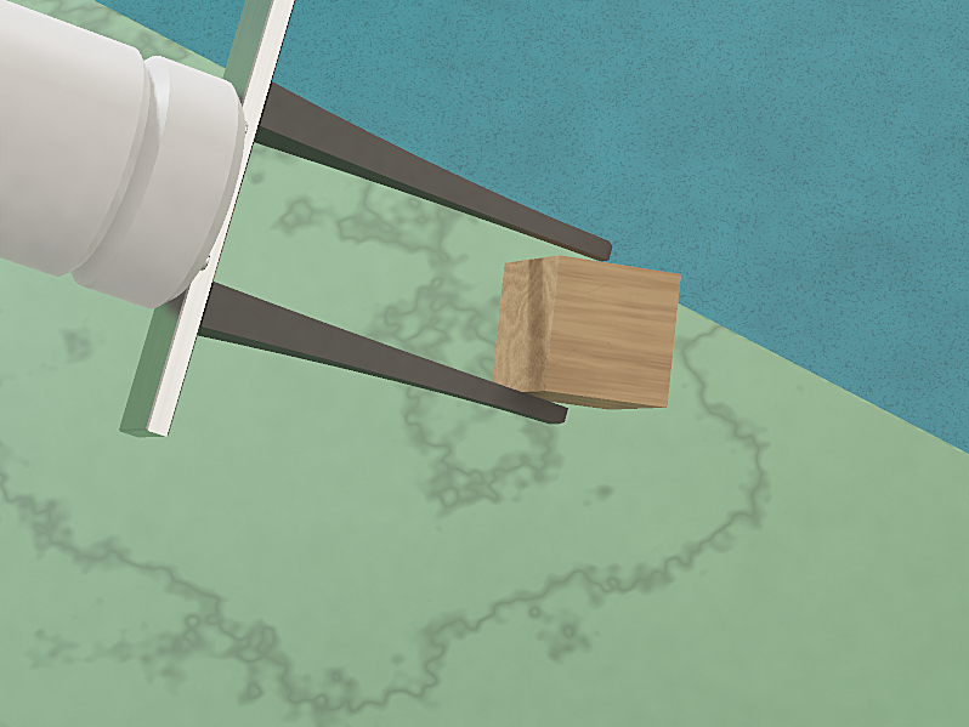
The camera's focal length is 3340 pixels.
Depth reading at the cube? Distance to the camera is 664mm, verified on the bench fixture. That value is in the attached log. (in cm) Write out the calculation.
Distance = 66.4 cm (as stated)
There's nothing to calculate: the depth is 66.4 cm.
